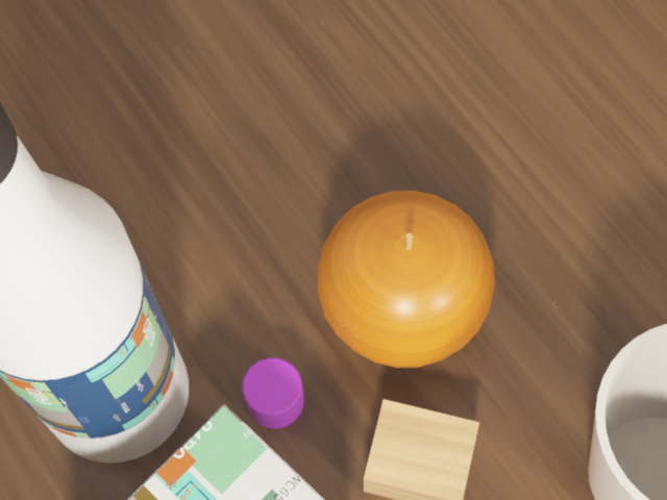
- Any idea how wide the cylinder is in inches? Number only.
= 0.9
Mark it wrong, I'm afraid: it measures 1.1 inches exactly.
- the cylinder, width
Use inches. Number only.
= 1.1
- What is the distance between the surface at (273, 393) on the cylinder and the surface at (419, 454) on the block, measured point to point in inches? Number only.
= 3
